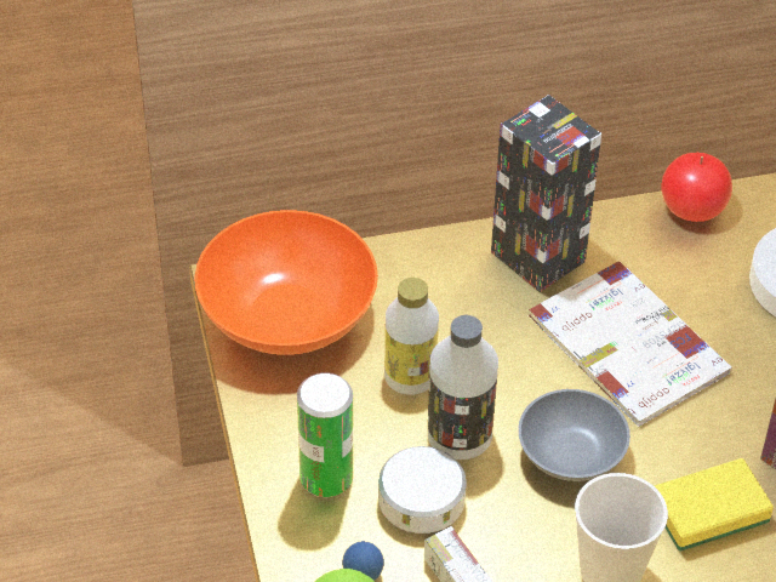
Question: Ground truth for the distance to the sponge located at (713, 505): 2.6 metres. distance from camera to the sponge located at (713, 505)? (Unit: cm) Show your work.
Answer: Depth = 260.0 cm (from the question)
So the depth is 260.0 cm.
